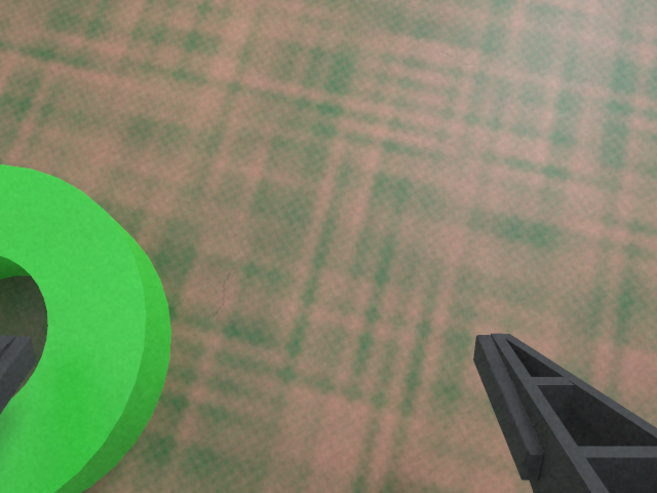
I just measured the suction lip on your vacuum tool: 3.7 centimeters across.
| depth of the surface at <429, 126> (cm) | 14.6 |
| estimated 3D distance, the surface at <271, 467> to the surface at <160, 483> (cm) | 2.3 |
